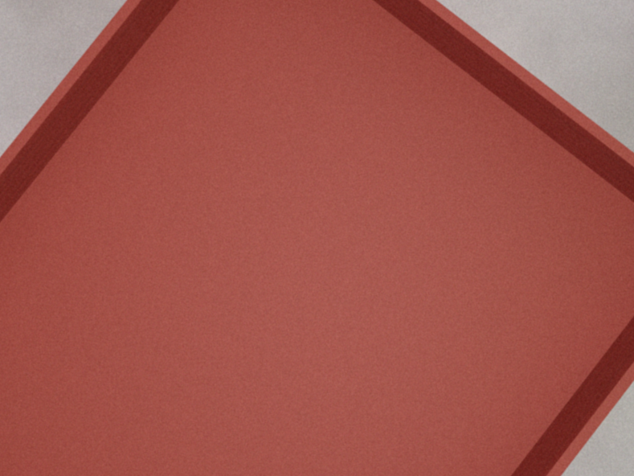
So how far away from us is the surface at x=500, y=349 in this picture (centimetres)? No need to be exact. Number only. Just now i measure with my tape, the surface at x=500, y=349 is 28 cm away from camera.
28

